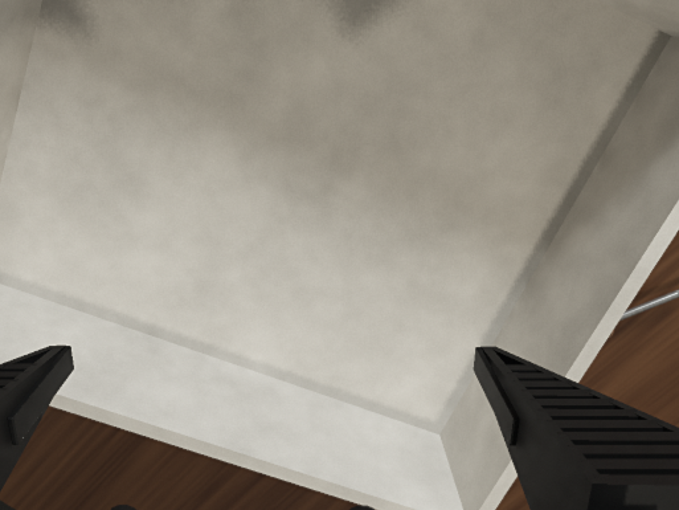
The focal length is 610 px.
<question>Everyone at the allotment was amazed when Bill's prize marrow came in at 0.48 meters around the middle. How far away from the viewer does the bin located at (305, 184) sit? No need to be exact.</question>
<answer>0.34 meters</answer>
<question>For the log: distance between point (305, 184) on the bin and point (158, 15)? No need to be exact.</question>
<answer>0.11 meters</answer>
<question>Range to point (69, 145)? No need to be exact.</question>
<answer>0.33 meters</answer>
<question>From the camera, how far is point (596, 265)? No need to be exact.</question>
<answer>0.31 meters</answer>
